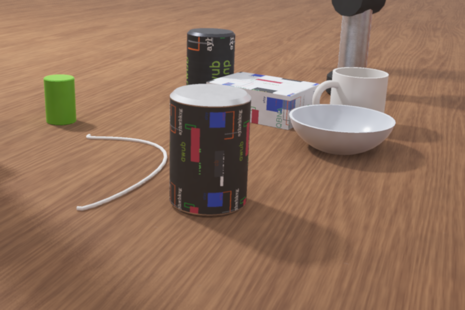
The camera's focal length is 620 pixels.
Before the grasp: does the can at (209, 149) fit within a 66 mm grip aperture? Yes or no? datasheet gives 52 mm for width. yes
